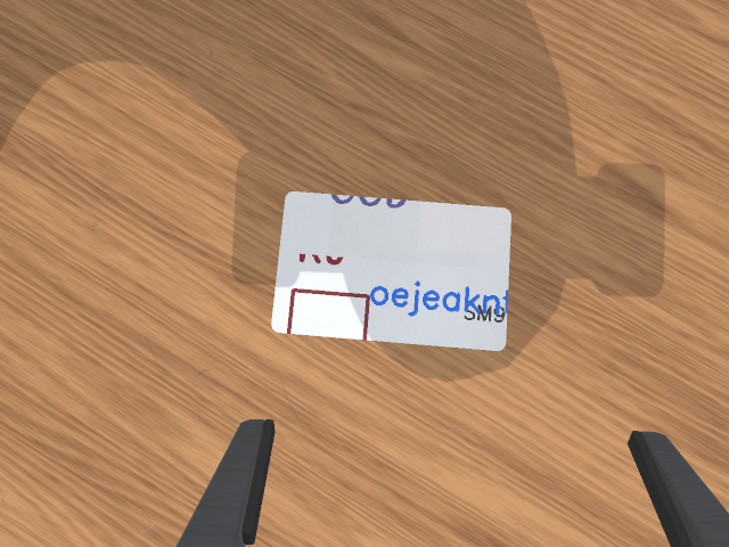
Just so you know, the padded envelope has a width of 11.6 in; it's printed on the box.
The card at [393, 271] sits 8.7 in from the camera.
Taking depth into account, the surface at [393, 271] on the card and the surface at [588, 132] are 3.7 in apart.
